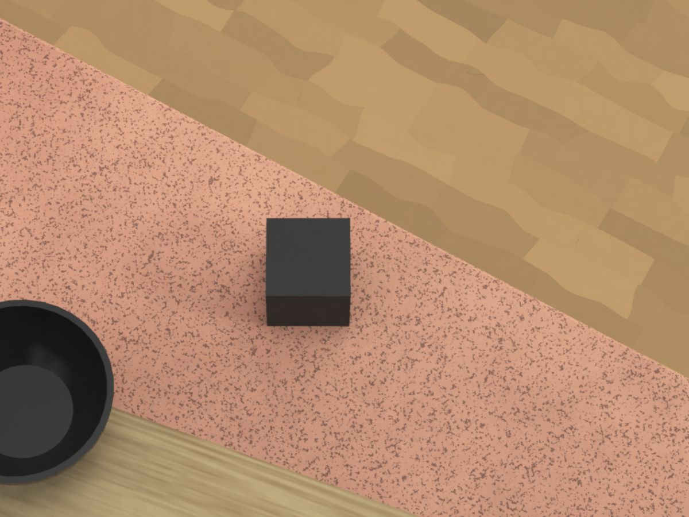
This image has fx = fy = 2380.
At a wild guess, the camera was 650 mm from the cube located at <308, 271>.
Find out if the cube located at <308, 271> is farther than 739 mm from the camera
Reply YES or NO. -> YES
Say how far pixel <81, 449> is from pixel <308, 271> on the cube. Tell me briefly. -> I get 127 mm.
